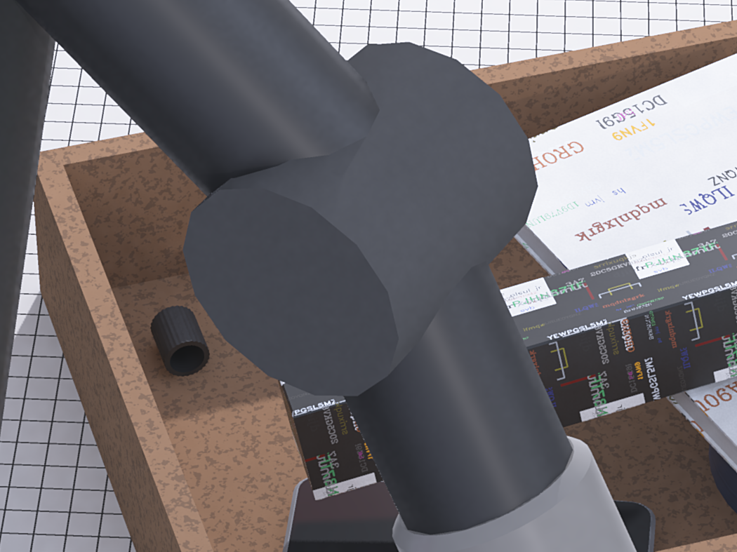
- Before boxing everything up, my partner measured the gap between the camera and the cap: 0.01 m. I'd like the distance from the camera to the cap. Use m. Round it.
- About 1.5 m, going by the photo. Is 0.01 m a typo?
